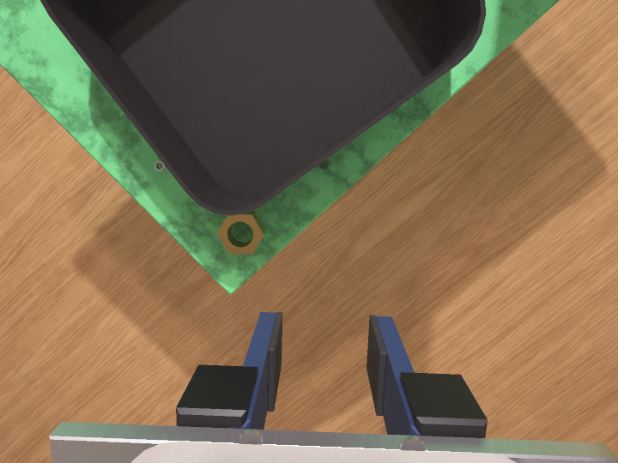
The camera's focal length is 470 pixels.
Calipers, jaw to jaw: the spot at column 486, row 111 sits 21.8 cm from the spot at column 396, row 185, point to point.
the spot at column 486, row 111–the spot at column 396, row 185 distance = 21.8 cm
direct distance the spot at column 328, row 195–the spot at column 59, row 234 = 78.5 cm
